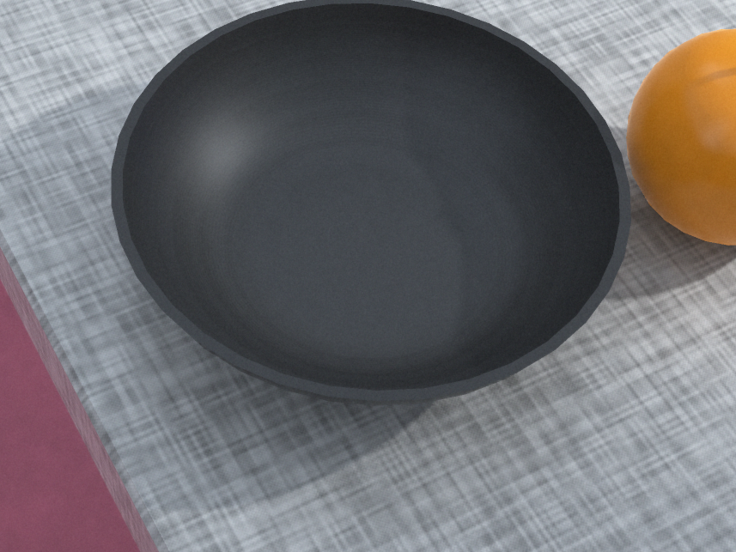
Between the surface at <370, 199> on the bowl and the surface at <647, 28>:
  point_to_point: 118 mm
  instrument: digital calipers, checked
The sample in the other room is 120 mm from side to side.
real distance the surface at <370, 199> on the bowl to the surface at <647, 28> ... 118 mm.
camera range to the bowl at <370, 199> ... 437 mm.
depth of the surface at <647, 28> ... 491 mm.
